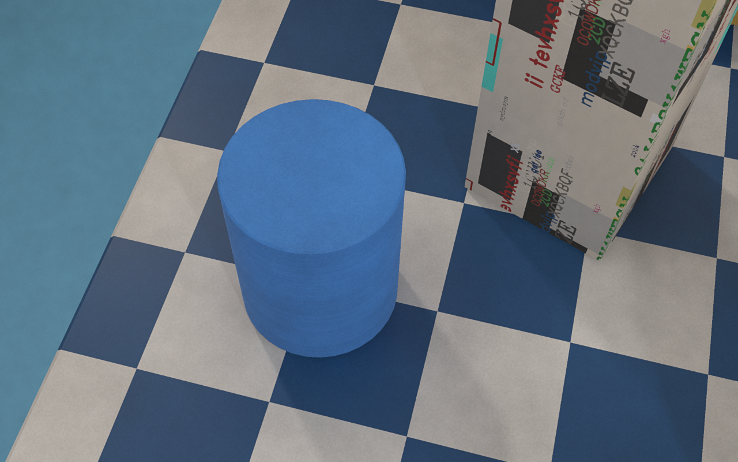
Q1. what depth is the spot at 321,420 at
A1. 13.7 inches

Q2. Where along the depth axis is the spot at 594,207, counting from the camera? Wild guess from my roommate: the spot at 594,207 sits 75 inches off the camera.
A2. 14.1 inches

